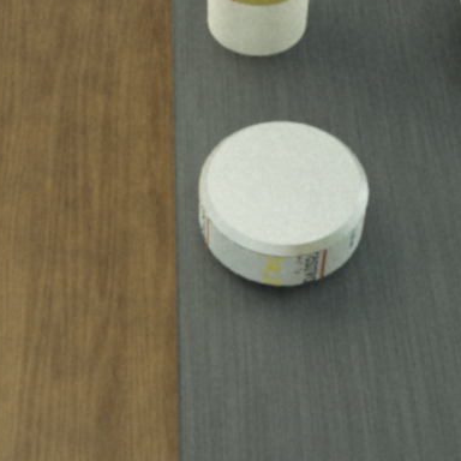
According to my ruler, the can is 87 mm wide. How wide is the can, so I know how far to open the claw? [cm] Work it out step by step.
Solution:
Real size ≈ 8.7 cm (from the question)
So the width is 8.7 cm.
